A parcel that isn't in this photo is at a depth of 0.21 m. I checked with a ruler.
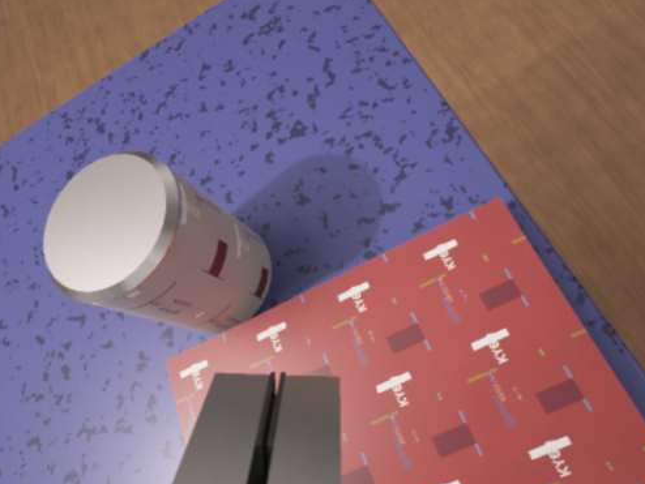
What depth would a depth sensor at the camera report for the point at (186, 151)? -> About 0.351 m.
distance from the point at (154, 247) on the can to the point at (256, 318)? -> About 0.094 m.
